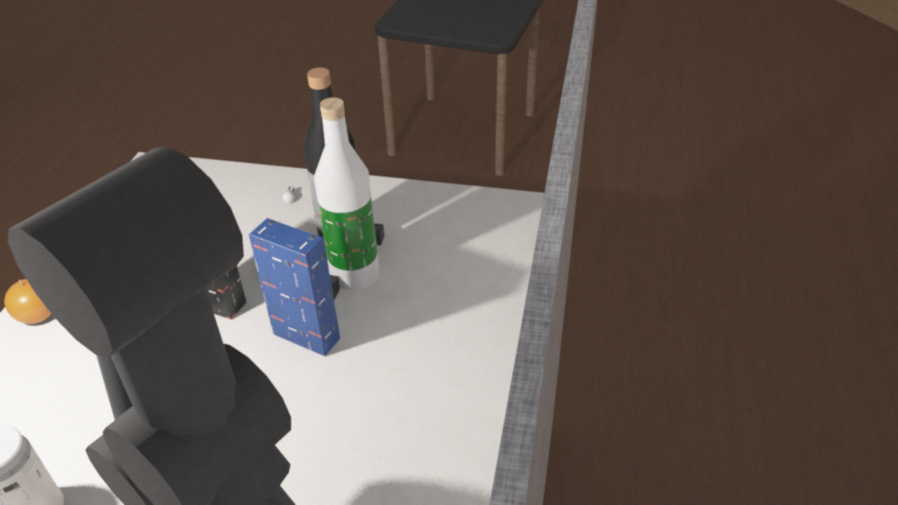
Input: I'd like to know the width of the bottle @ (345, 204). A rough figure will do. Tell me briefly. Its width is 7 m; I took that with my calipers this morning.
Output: 7 m can't be right. It looks like about 7 centimeters.
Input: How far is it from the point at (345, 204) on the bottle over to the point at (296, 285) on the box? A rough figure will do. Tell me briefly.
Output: roughly 14 centimeters
